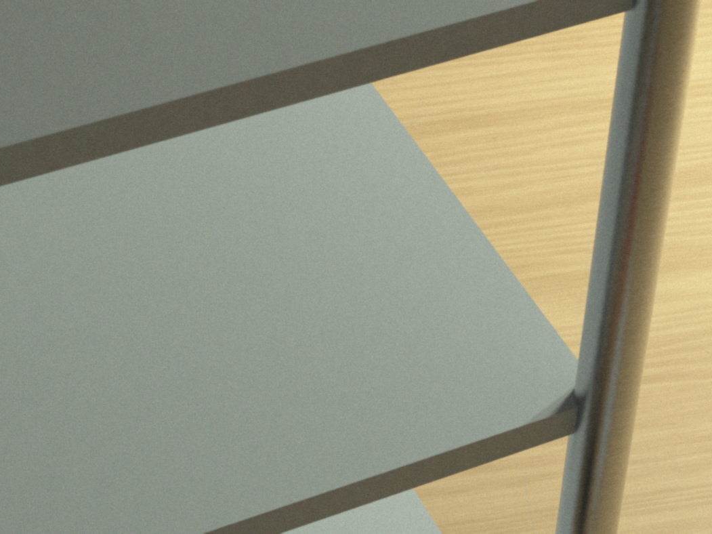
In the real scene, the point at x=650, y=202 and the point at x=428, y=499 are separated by 42.8 centimeters, point to point.
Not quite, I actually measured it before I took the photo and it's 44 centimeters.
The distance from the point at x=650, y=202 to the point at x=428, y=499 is 44 centimeters.
